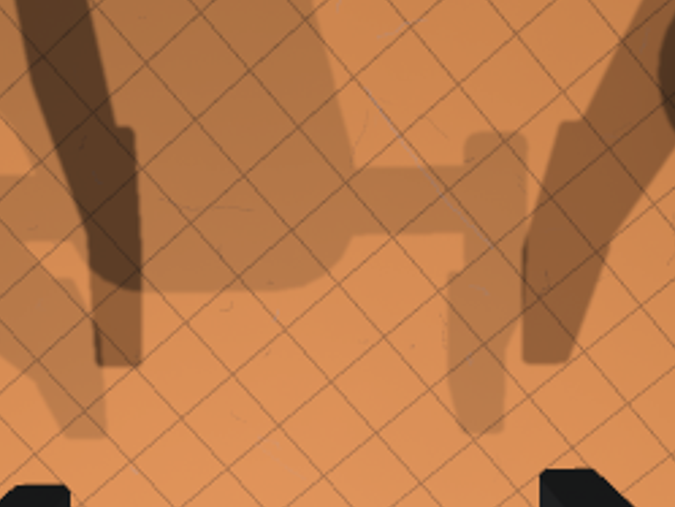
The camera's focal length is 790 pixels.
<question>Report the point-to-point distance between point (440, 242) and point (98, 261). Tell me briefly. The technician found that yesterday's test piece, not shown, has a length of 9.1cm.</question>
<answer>Somewhere around 8.1cm.</answer>
